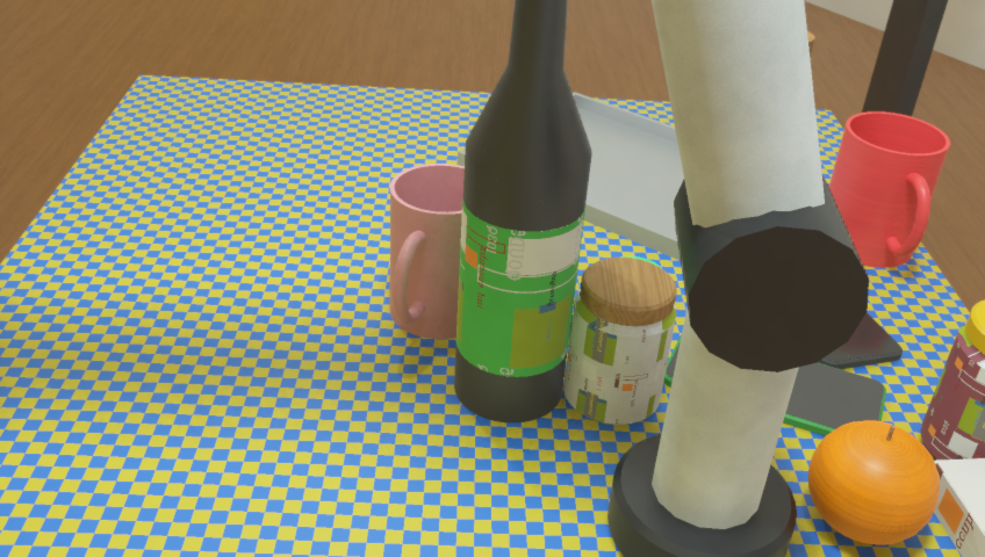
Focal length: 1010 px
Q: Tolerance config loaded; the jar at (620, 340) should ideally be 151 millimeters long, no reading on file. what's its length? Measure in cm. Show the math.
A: Depth ≈ 66.6 cm
Edge pixels: (603, 422), (635, 258)
Size in pixels = sqrt((635 - 603)^2 + (422 - 258)^2) = 167 px
Physical size = depth * size in pixels / focal length = 66.6 * 167 / 1010 = 11.0 cm
